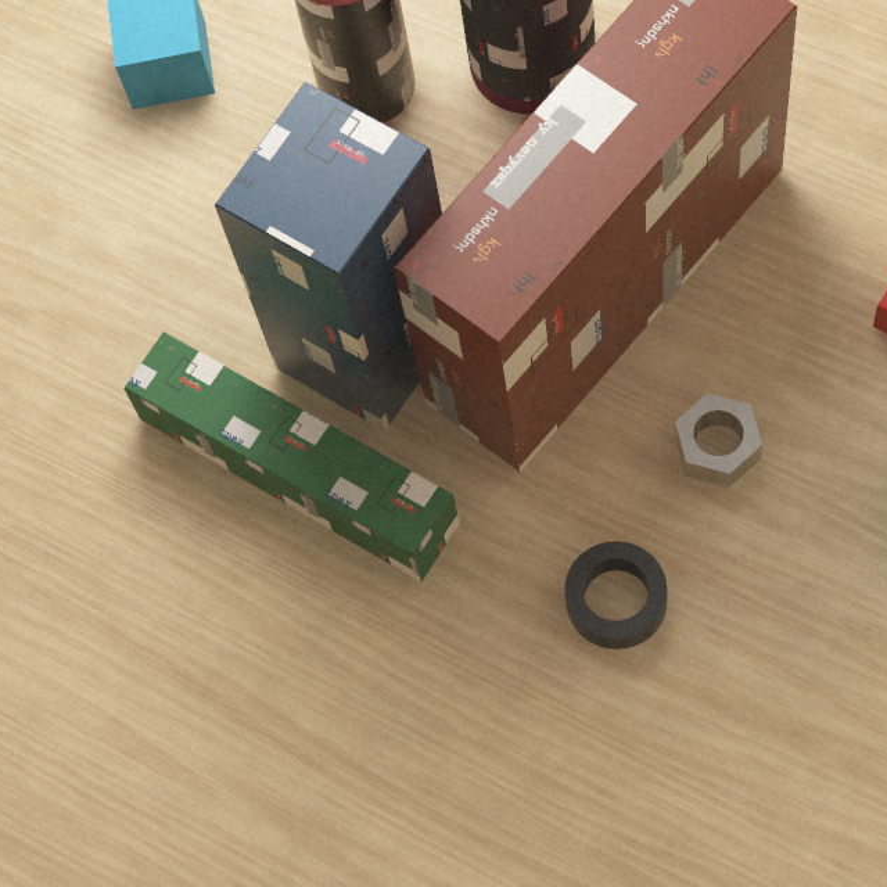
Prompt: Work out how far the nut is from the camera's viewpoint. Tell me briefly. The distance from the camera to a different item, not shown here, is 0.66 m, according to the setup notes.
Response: About 1.23 m.

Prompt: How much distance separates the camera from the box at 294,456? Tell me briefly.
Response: Approximately 1.22 m.

